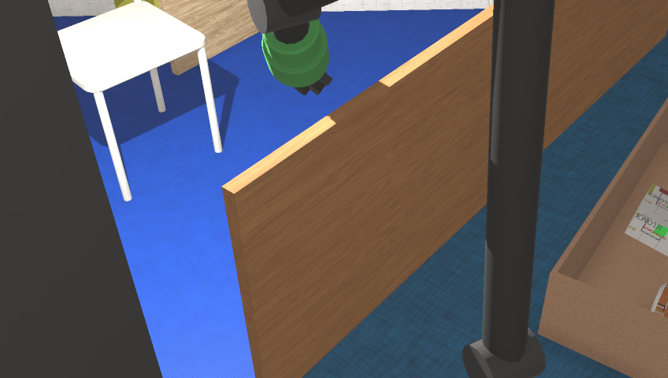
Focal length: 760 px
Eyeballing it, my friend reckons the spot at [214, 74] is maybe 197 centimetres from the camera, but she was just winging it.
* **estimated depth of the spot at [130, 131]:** 289 centimetres
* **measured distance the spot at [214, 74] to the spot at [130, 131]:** 48 centimetres
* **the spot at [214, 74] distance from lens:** 319 centimetres
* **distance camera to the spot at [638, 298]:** 108 centimetres
